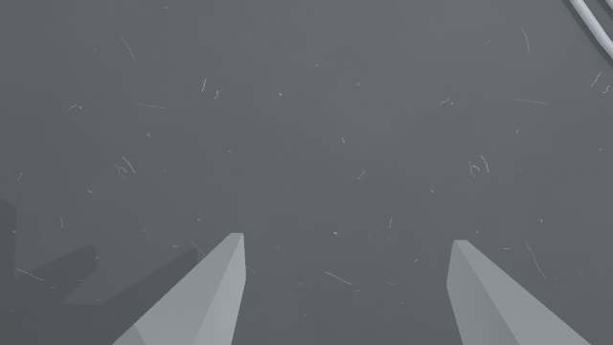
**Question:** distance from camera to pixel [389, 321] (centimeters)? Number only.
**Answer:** 24

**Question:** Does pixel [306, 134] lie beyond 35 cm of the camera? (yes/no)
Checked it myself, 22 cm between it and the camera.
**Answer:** No.

